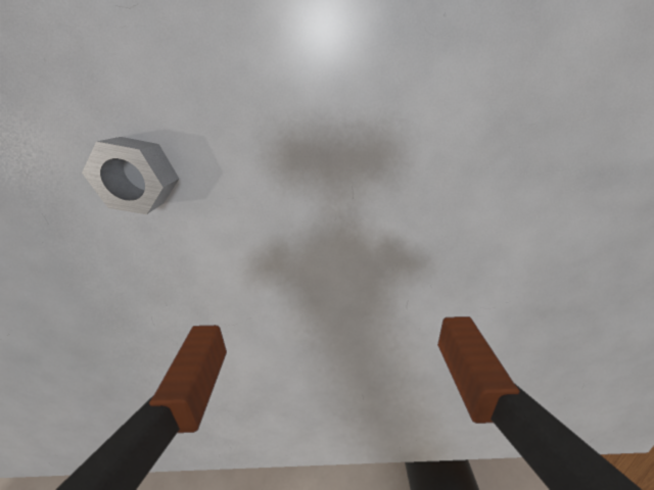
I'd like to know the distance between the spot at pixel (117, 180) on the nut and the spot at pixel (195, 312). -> 4.5 inches.
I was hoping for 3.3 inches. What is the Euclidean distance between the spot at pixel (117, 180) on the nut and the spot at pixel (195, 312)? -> 4.5 inches.
